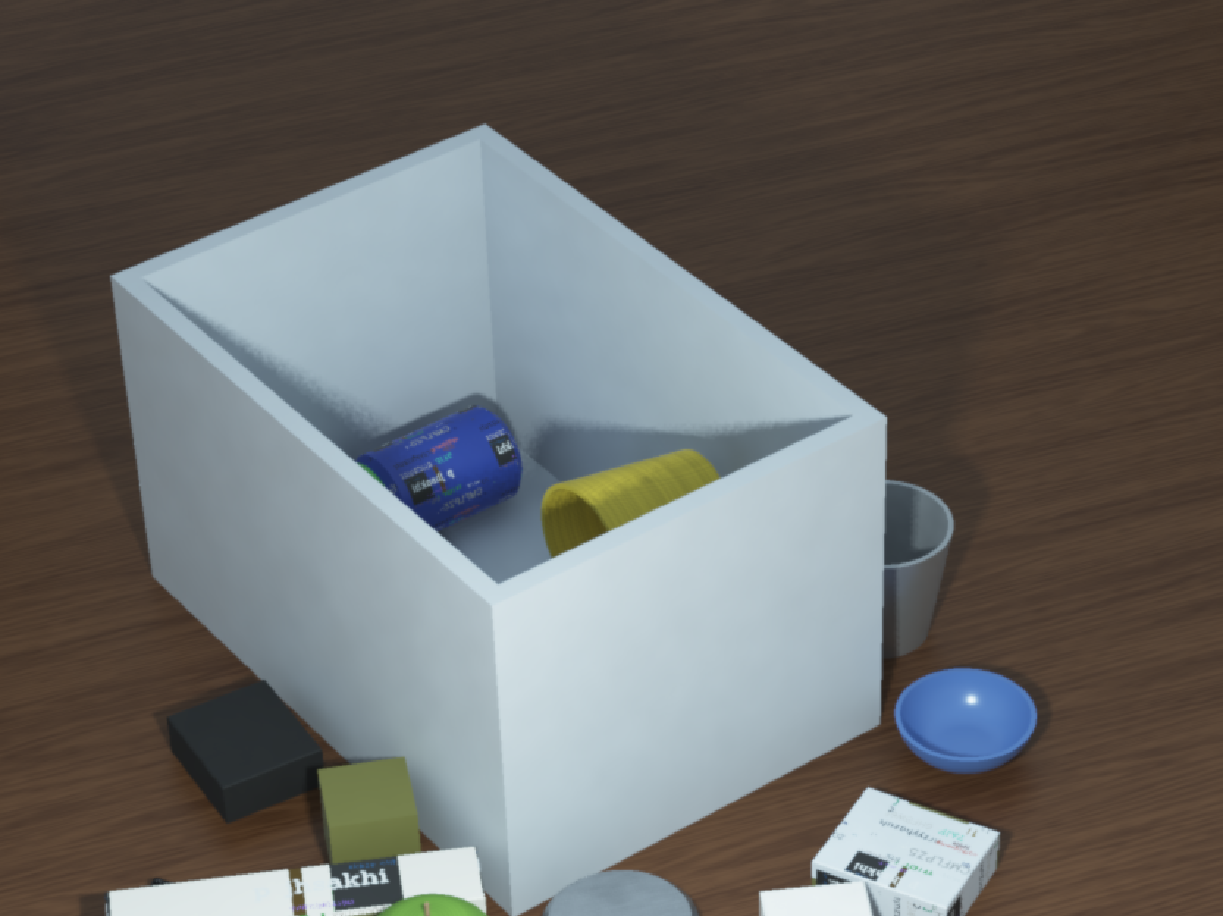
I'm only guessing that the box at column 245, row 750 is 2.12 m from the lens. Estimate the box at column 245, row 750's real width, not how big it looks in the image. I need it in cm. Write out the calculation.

Distance from the camera ≈ 212.6 cm
Opposite edges: (190, 773), (303, 727)
Size in pixels = √((303 − 190)² + (773 − 727)²) = 122 px
Focal length ≈ 3760 px
Physical size = distance from the camera × size in pixels / focal length = 212.6 × 122 / 3760 = 6.9 cm
